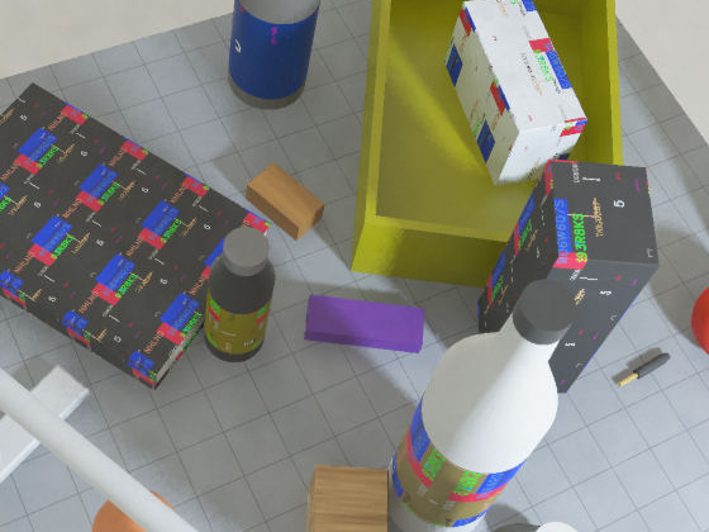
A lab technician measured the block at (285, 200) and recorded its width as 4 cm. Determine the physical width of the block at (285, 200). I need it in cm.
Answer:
4 cm
